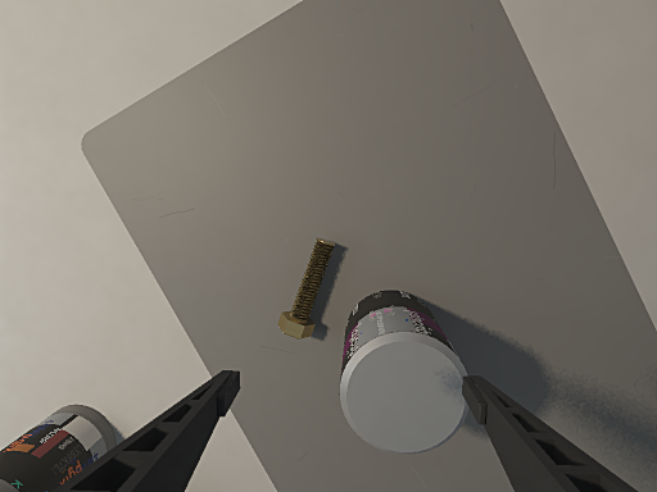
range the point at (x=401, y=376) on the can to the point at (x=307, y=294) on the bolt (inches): 4.5
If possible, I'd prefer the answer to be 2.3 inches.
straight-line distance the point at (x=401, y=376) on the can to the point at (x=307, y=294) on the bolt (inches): 4.5
